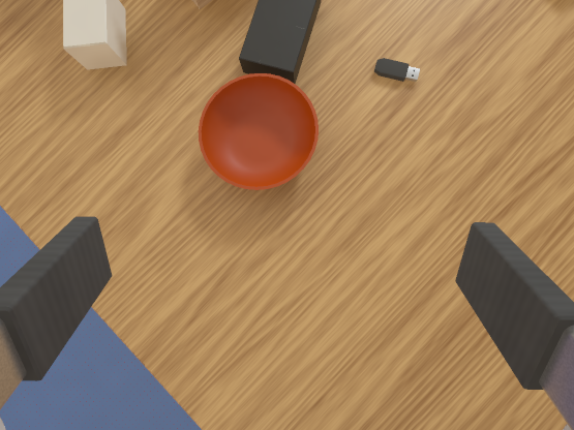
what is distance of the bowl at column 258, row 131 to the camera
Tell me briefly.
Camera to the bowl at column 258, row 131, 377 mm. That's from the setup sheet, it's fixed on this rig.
Using the given value, 377 mm.
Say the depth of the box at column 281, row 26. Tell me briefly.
The camera is 362 mm from the box at column 281, row 26.
